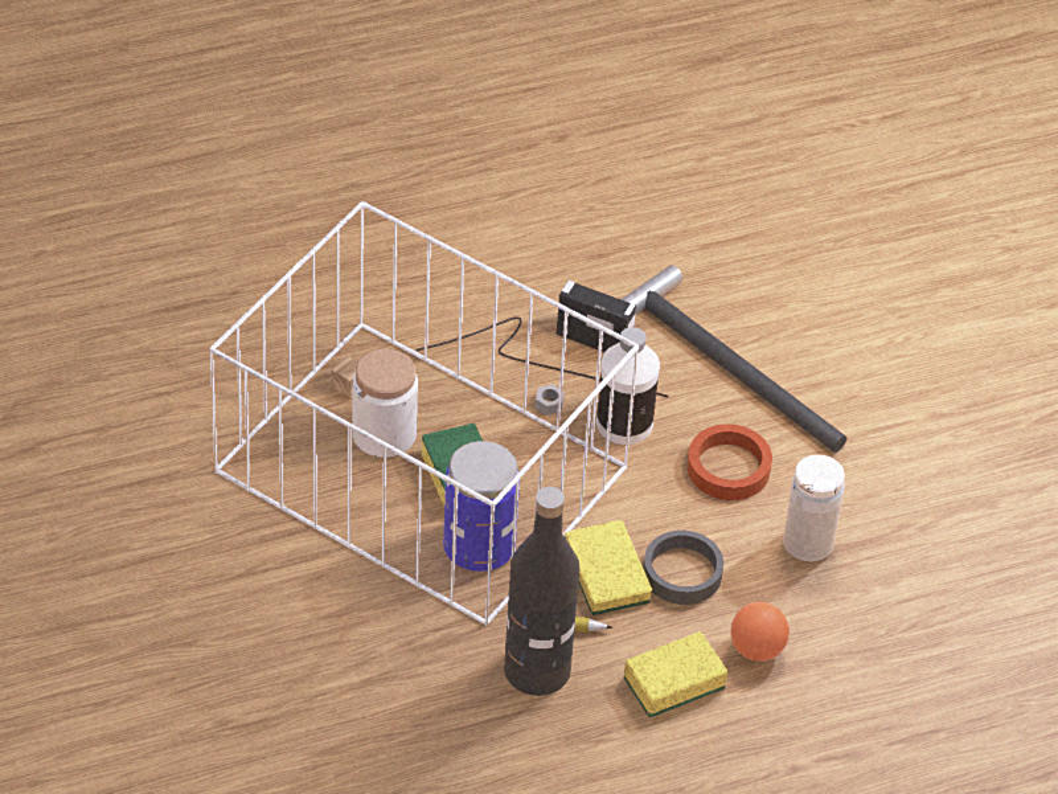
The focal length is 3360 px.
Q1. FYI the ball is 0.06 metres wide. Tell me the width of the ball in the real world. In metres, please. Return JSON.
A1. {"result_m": 0.06}

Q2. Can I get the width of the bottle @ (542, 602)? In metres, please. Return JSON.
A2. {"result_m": 0.07}

